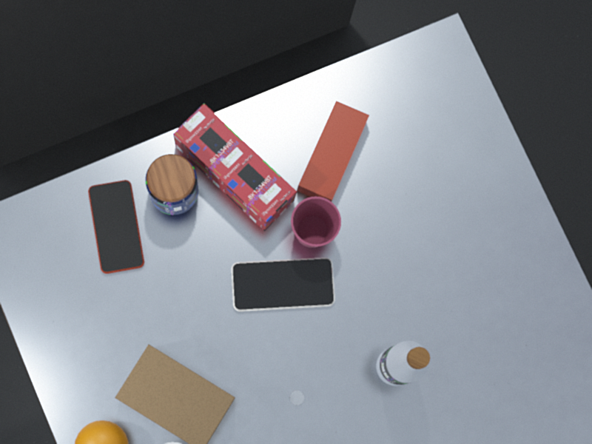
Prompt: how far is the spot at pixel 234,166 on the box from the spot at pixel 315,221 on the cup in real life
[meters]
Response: 0.17 metres

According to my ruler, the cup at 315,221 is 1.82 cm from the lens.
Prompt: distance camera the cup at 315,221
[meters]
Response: I think there's been a mix-up: it looks like 1.82 metres, not 1.82 cm.

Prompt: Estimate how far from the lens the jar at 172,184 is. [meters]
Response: 1.71 metres

